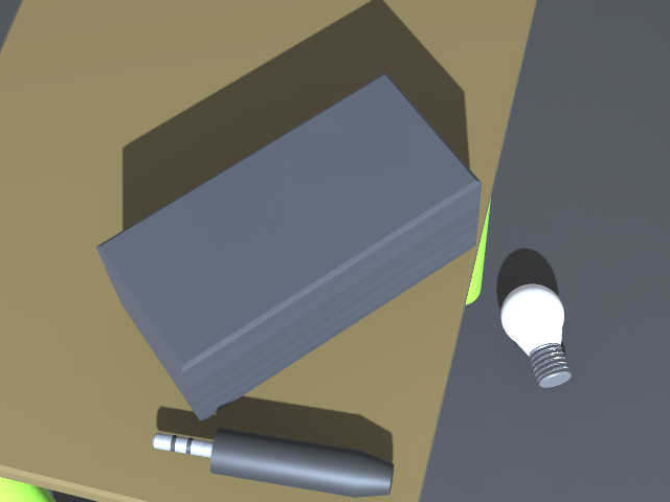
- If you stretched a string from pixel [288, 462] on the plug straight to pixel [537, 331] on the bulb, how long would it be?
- Approximately 0.206 meters.
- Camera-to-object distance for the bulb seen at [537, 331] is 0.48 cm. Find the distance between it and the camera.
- That 0.48 cm doesn't fit this picture. I'd estimate 0.481 meters.
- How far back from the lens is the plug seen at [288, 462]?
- Approximately 0.292 meters.
